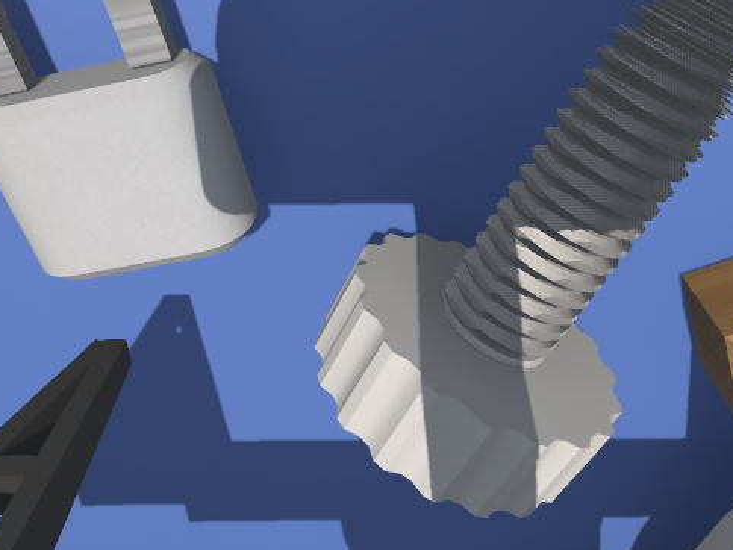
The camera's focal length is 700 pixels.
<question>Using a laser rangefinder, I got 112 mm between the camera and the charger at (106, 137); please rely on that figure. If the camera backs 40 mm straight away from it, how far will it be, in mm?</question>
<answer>152</answer>
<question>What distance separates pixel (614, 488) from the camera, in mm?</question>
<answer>192</answer>
